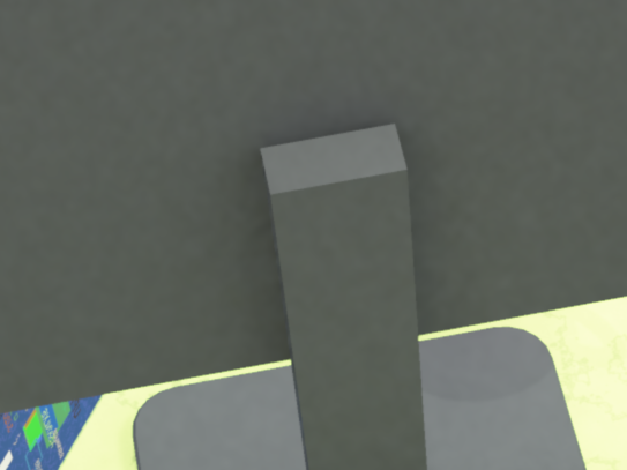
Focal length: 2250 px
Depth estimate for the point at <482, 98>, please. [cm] 90.4 centimetres
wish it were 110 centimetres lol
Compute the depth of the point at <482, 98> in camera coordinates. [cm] 90.4 centimetres
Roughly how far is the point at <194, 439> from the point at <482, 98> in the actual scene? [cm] 31.3 centimetres
